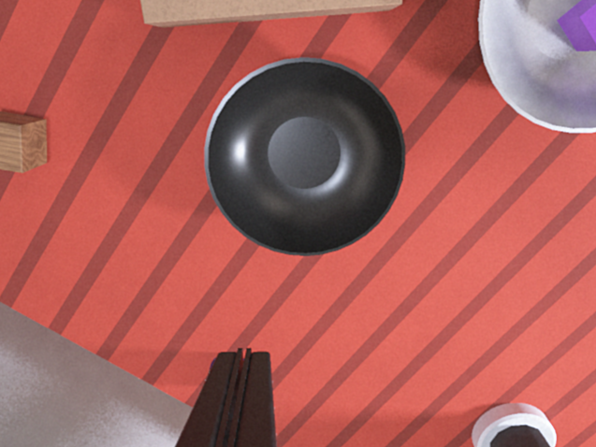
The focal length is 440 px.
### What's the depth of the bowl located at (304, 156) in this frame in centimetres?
The camera is 41.3 cm from the bowl located at (304, 156).

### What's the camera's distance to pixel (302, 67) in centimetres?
I'd estimate 35.8 cm.

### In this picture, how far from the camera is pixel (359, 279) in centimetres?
I'd say 46.2 cm.

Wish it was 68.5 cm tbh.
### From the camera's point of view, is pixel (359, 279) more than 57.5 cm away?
No

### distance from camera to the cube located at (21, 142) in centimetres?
Its depth is about 37.3 cm.

